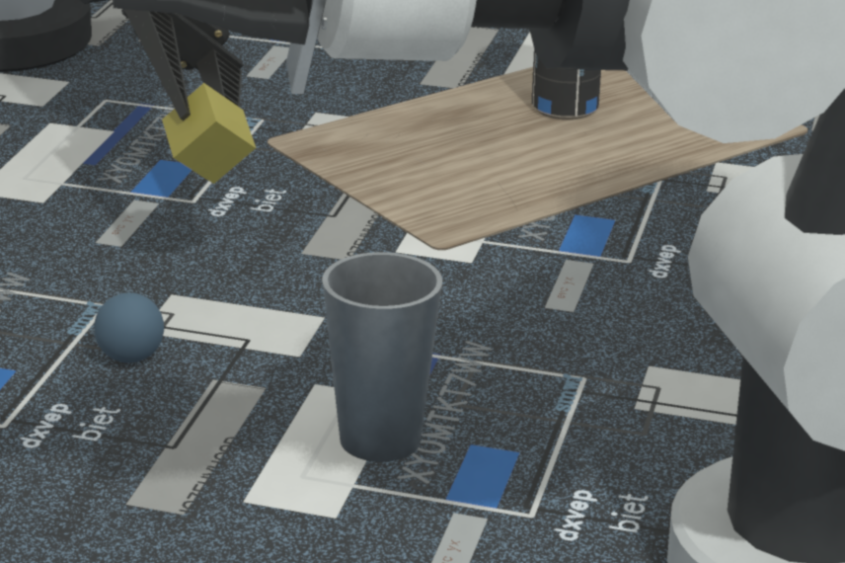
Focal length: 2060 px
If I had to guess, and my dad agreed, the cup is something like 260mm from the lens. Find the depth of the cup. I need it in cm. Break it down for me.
Physical size ≈ 5.6 cm
Edges: (331, 357), (431, 357)
Size in the image = 431 − 331 = 100 px
Depth = focal length × physical size / size in the image = 2060 × 5.6 / 100 = 115.4 cm
